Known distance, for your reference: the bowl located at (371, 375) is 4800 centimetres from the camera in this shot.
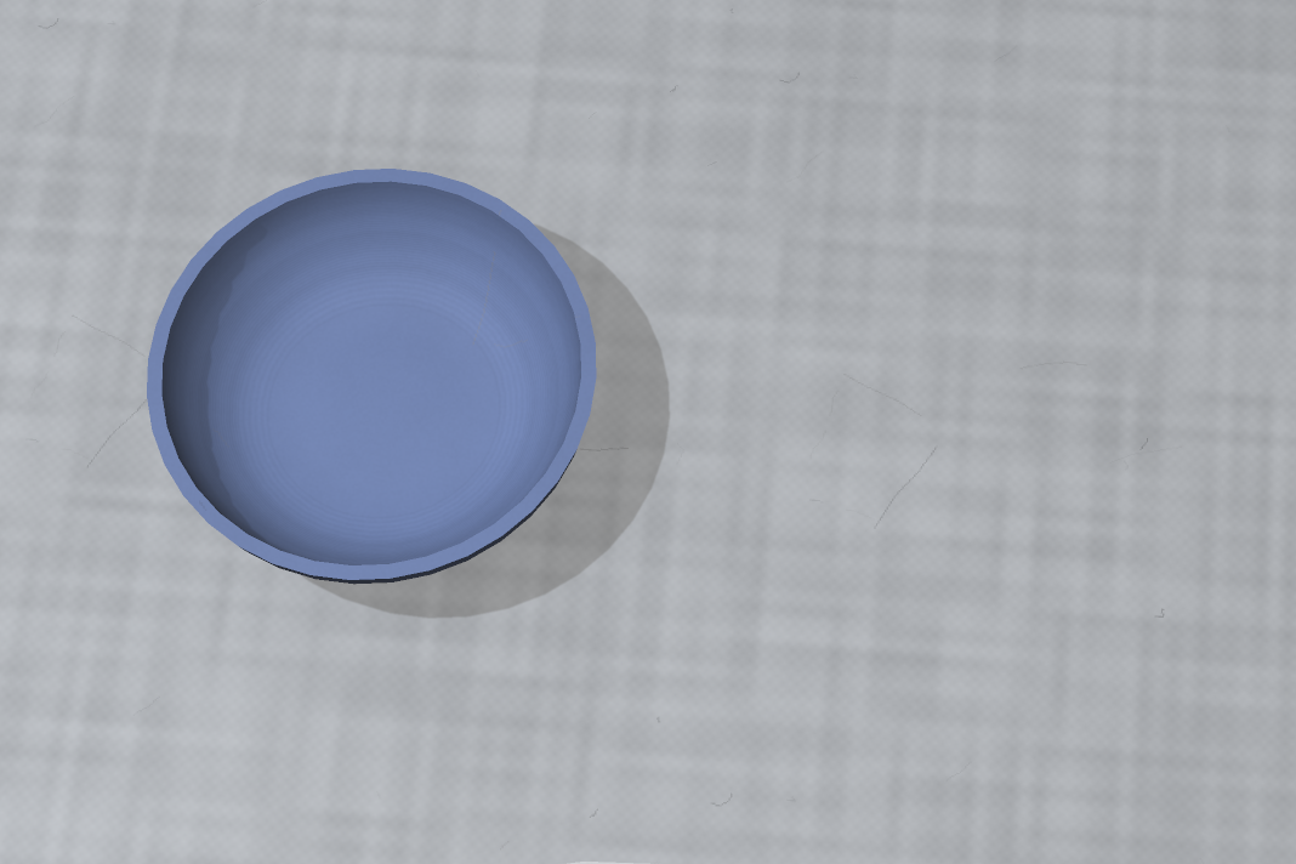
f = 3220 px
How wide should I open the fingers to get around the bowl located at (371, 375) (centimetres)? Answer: Close to 8.9 centimetres.
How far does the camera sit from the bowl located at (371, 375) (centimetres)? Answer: Roughly 66.2 centimetres. The 4800 centimetres figure must have the wrong number or unit.
